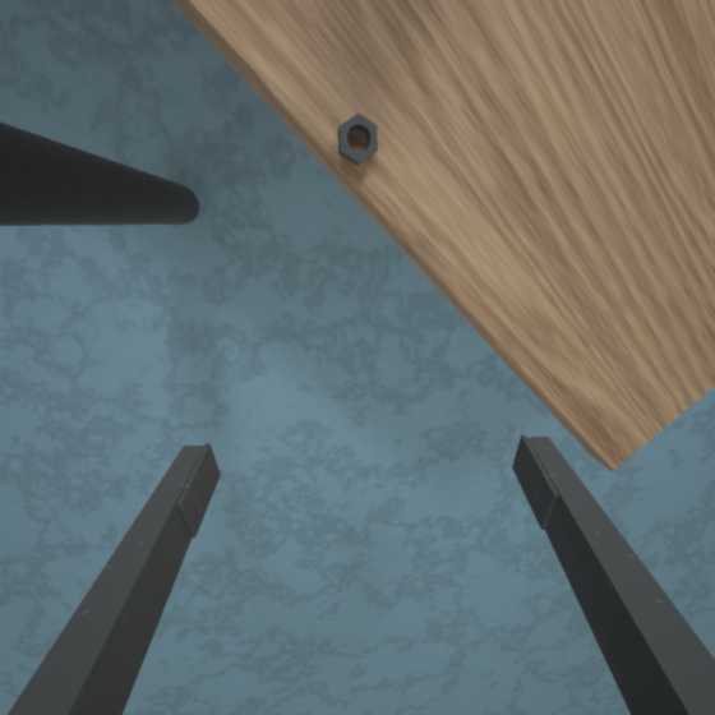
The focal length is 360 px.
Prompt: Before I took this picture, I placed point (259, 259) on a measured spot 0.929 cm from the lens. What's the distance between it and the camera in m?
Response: 0.929 cm can't be right. It looks like about 0.929 m.

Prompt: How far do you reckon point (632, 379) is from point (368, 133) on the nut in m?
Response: approx 0.265 m

